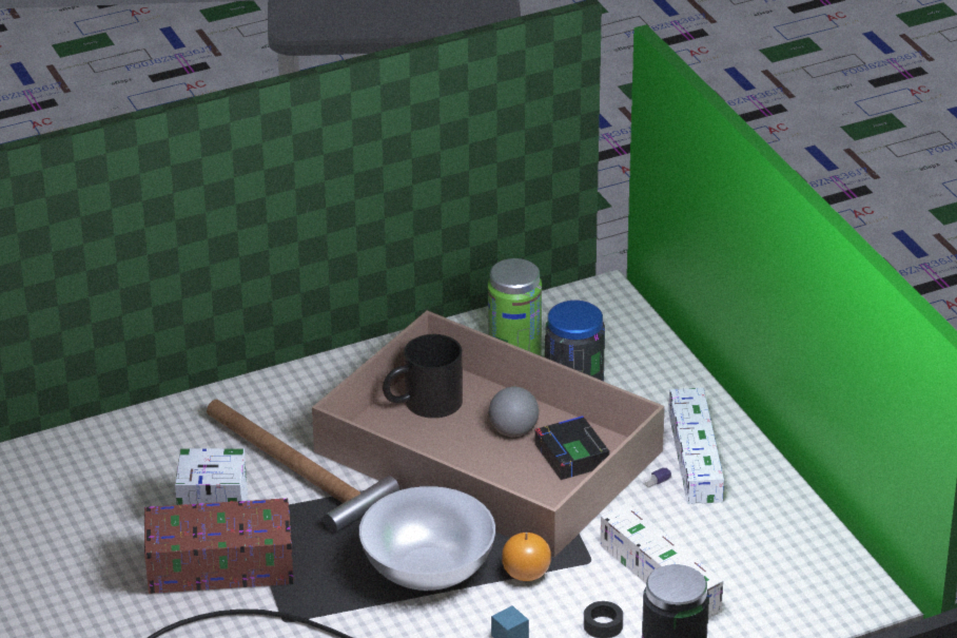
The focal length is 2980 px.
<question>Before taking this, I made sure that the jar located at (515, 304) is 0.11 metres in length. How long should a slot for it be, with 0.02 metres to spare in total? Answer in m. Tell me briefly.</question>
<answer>That comes to 0.13 metres.</answer>
